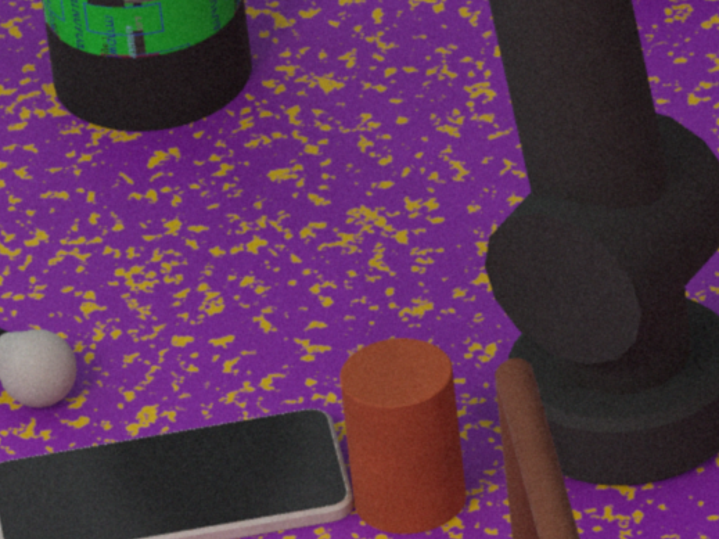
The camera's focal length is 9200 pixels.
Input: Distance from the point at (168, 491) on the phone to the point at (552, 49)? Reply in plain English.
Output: That's roughly 0.26 meters.
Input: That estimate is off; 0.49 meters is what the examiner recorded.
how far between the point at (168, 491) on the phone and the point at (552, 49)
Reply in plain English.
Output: 0.49 meters, as you mentioned.
